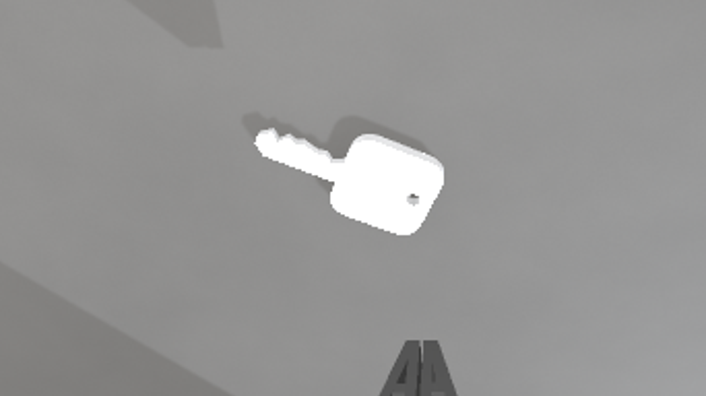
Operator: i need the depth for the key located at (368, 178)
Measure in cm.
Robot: 17.8
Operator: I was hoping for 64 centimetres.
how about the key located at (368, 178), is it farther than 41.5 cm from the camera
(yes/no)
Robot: No
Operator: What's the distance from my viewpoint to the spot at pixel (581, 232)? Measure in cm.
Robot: 18.2
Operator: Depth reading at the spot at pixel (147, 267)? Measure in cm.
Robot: 21.5
